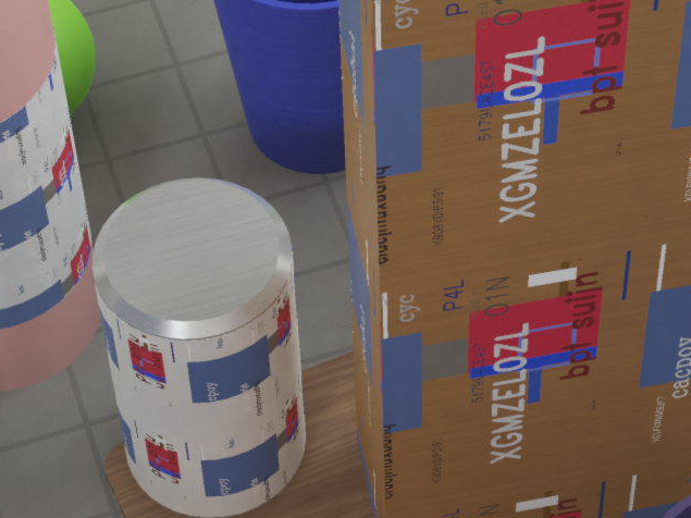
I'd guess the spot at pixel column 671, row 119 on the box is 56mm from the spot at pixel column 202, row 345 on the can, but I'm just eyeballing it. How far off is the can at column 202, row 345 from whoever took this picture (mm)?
799mm

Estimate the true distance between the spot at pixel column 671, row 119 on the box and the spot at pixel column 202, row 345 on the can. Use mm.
185mm

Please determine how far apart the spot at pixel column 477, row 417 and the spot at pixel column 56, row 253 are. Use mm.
175mm

